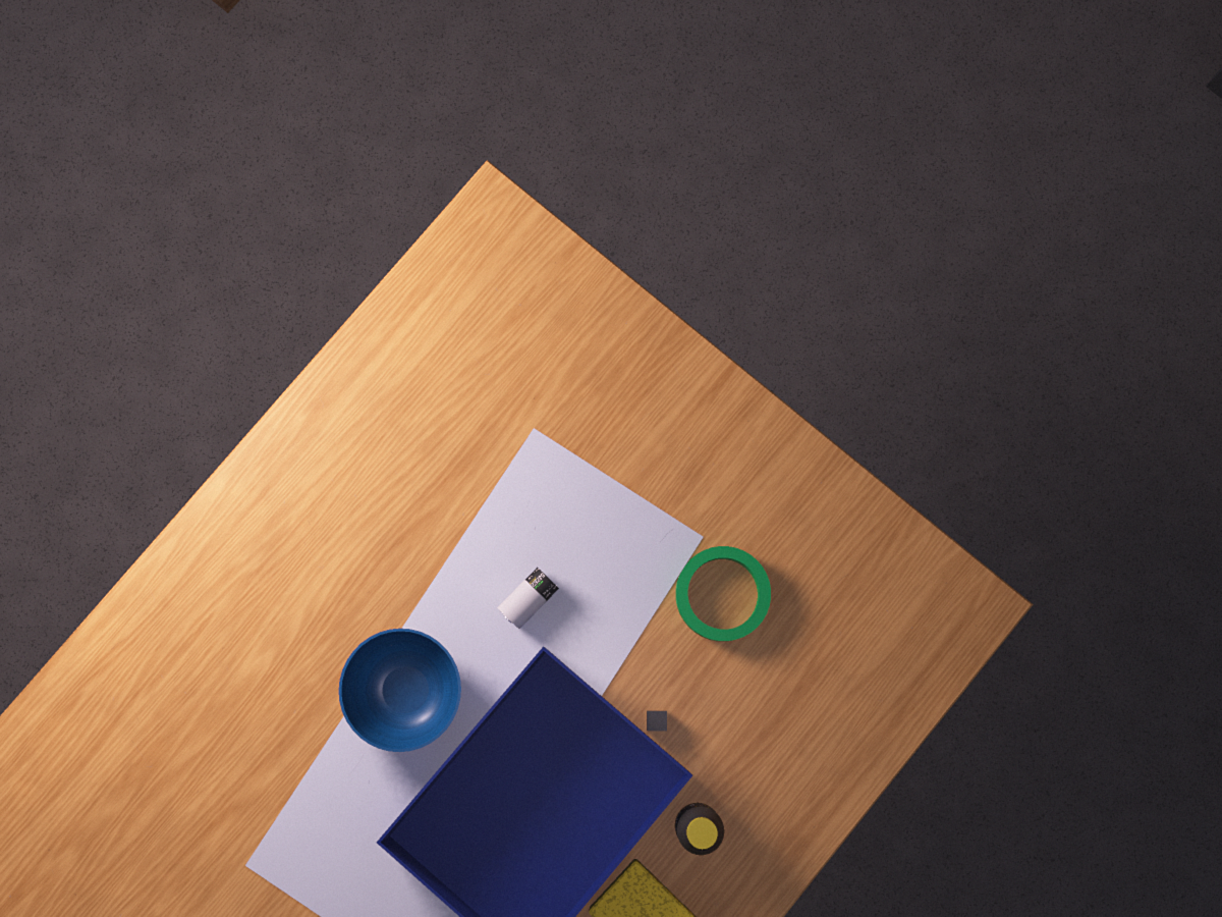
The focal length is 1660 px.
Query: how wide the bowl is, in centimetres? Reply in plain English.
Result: 13 cm
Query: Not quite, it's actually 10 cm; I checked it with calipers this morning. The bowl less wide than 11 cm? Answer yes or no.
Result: yes
